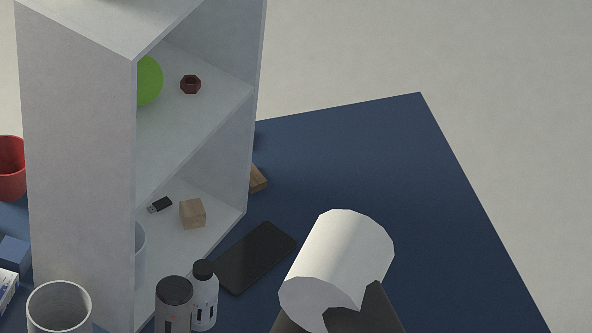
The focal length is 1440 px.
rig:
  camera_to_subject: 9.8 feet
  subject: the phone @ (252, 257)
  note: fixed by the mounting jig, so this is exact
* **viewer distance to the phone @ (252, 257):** 9.8 feet
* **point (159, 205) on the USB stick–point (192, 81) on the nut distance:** 1.2 feet
